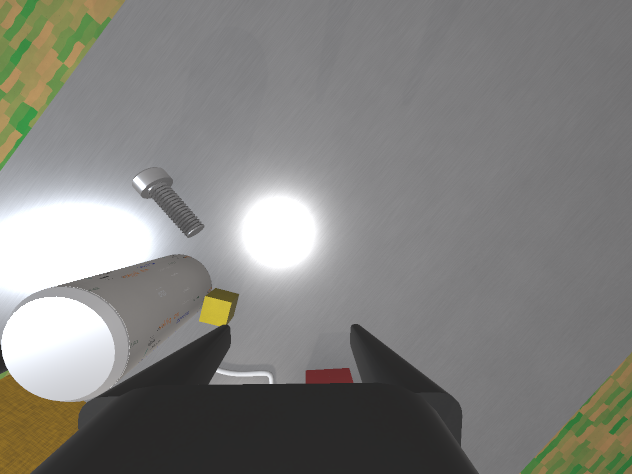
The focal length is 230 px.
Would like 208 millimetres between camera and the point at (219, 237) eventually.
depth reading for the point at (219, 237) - 242 millimetres
